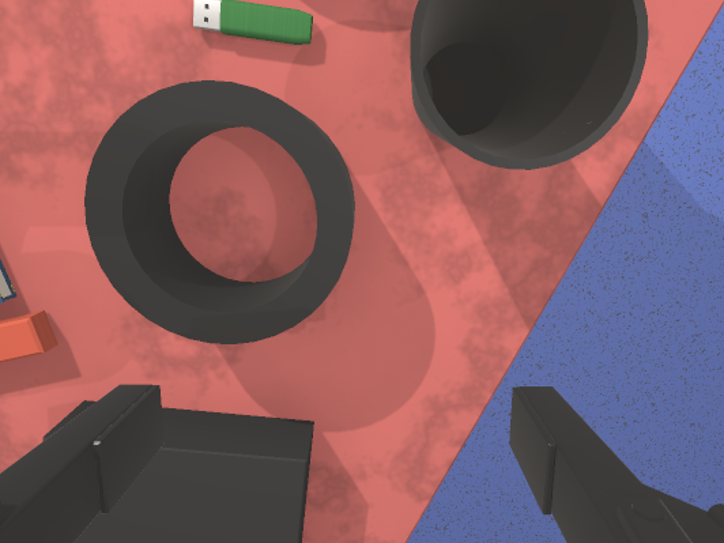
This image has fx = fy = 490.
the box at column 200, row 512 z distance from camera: 242 millimetres
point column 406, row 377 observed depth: 264 millimetres
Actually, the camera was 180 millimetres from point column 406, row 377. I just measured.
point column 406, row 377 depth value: 180 millimetres
